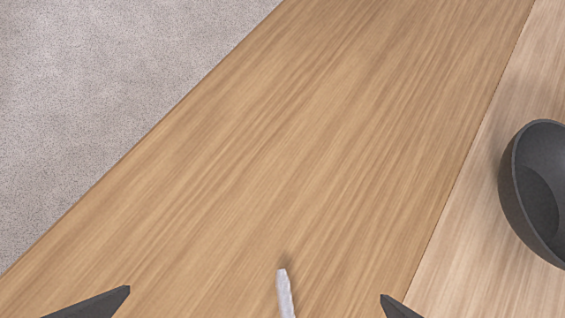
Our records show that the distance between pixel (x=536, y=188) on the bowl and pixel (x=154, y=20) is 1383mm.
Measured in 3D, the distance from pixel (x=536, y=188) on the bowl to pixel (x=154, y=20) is 1383mm.
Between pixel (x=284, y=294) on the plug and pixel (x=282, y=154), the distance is 105mm.
